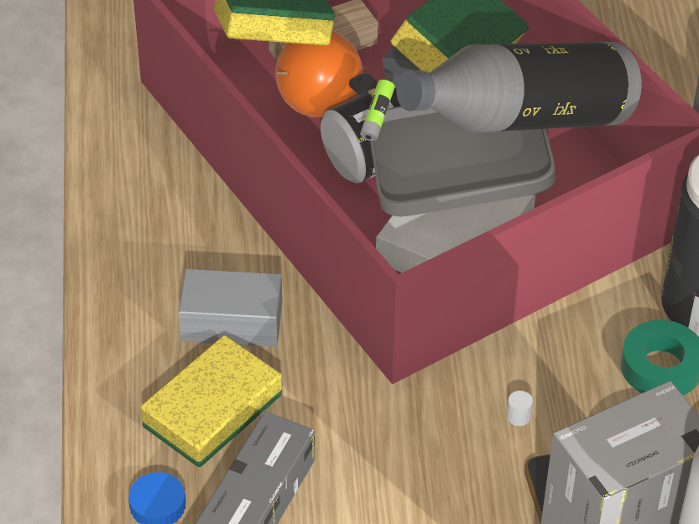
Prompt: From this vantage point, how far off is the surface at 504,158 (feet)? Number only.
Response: 5.5

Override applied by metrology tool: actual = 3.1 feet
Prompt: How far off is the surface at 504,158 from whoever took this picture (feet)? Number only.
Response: 3.1

